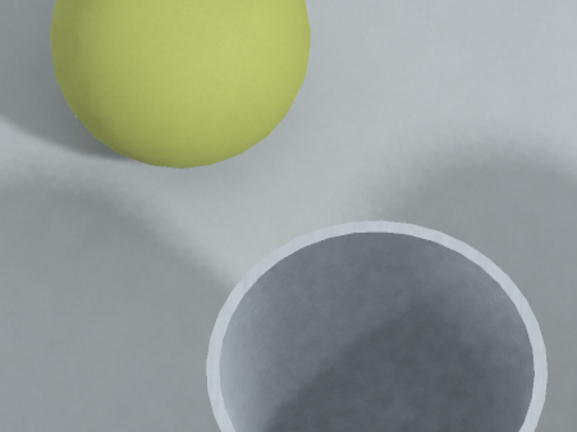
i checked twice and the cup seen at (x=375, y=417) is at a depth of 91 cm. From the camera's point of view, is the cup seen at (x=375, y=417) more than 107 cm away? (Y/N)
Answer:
N
